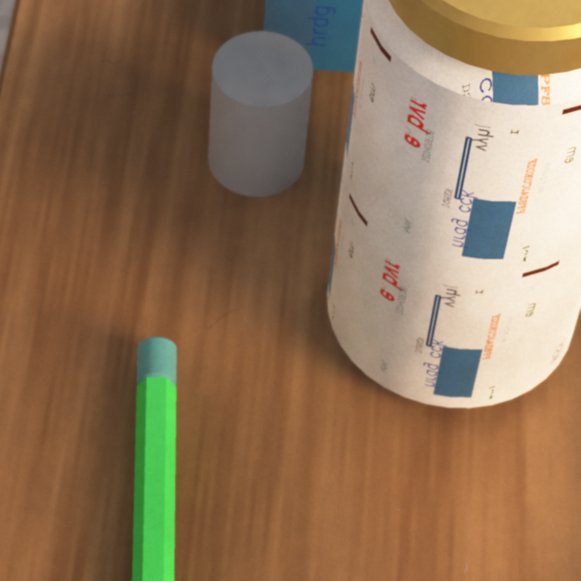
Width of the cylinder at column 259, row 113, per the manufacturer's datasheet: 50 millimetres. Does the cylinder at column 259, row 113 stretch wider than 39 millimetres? yes
